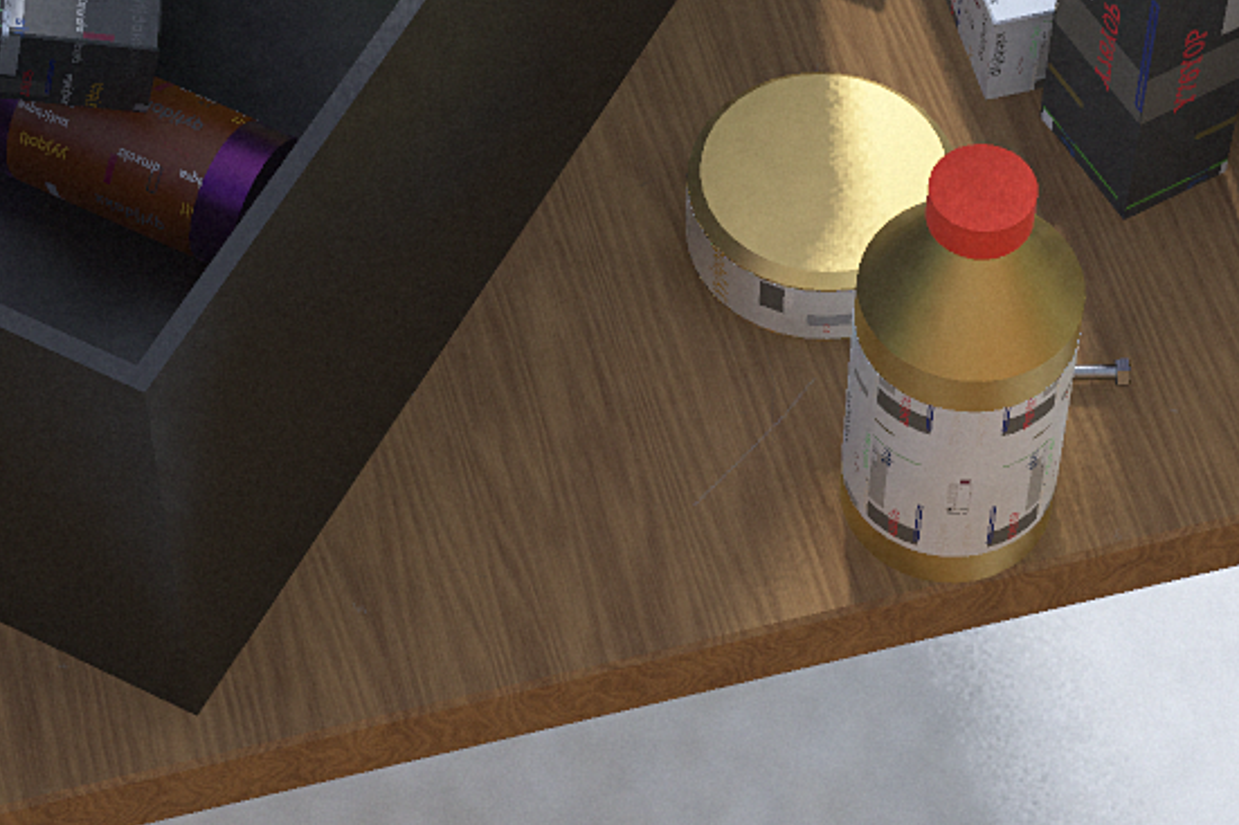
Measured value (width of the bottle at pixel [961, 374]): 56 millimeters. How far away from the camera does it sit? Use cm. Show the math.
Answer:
True size ≈ 5.6 cm (given)
Endpoints: (851, 347), (1072, 379)
Apparent size = √((1072 - 851)² + (379 - 347)²) = 223 px
Focal length ≈ 4160 px
Depth = focal length · true size / apparent size = 4160 · 5.6 / 223 = 104.5 cm
